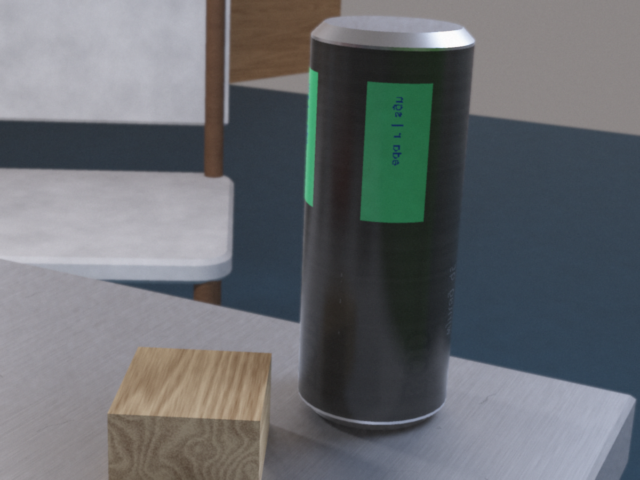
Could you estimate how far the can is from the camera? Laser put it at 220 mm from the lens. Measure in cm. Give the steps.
Distance = 22.0 cm (as stated)
There's nothing to calculate: the depth is 22.0 cm.
